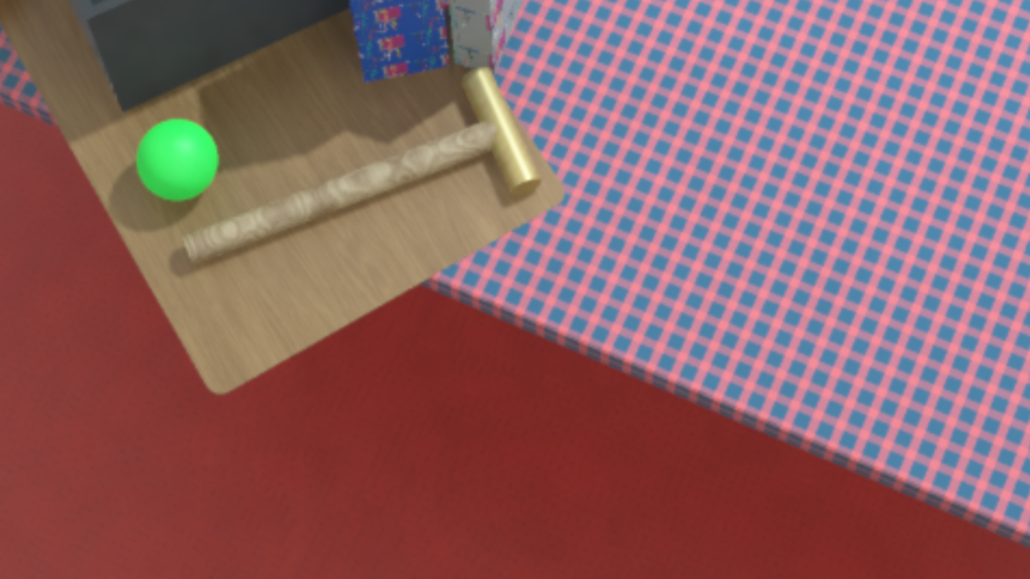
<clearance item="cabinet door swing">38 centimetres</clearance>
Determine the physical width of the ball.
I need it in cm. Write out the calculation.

Distance from the camera ≈ 189.4 cm
Edges: (137, 159), (215, 159)
Size in pixels = 215 − 137 = 78 px
Focal length ≈ 2330 px
True size = distance from the camera × size in pixels ÷ focal length = 189.4 × 78 ÷ 2330 = 6.3 cm
